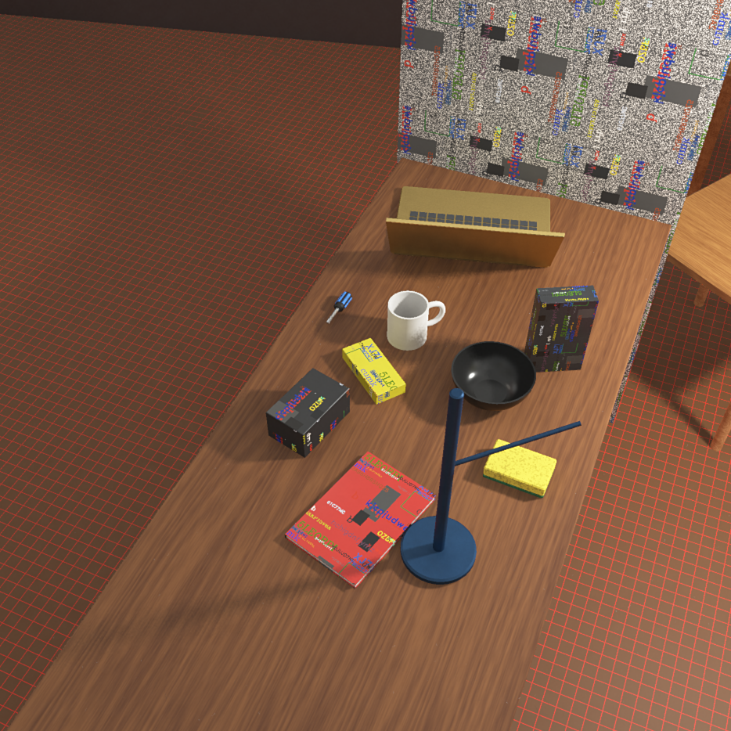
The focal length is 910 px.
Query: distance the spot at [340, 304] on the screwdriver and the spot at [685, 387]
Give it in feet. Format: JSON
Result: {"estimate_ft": 3.9}
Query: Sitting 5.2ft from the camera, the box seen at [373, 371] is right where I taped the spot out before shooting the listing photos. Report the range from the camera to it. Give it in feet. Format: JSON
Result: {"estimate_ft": 5.2}
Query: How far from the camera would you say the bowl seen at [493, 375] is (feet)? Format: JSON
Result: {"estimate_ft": 5.3}
